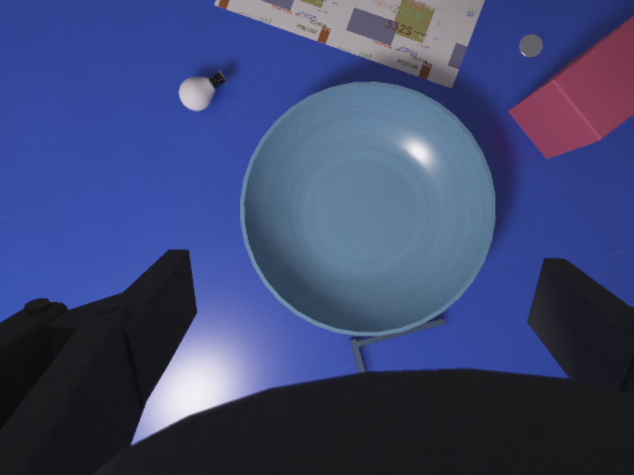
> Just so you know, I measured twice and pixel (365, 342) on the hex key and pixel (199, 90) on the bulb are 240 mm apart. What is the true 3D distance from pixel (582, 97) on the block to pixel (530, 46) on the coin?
91 mm
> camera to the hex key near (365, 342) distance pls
323 mm
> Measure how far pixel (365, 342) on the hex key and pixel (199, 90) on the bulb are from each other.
240 mm
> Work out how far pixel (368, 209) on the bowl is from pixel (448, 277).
83 mm
